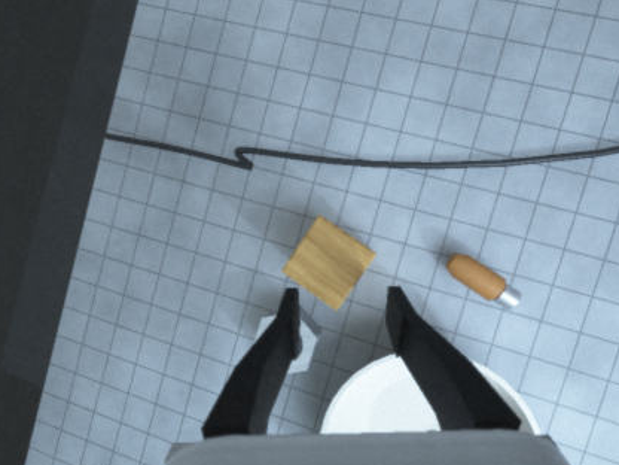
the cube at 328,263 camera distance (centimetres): 17.9
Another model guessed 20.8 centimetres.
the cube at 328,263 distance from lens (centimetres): 17.9
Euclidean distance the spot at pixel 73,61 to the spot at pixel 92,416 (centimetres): 115.4
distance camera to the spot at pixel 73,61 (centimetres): 102.8
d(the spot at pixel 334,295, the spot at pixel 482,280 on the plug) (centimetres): 9.1
